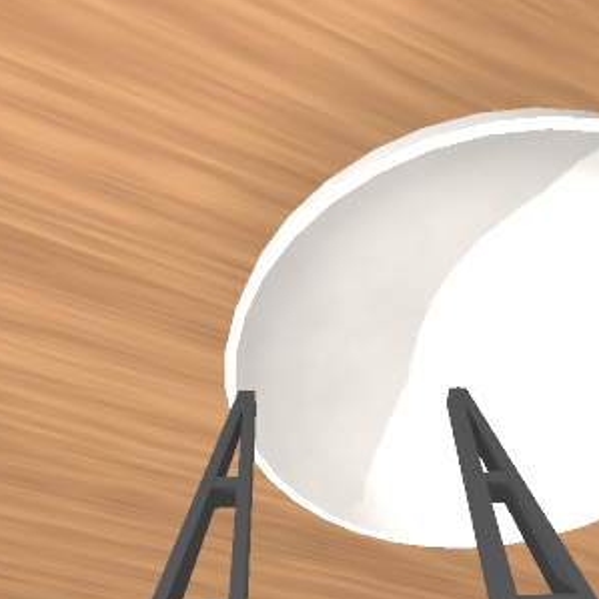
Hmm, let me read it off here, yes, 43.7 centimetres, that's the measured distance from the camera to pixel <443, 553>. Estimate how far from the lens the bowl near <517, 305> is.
32 centimetres
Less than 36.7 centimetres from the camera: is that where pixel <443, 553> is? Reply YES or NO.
NO
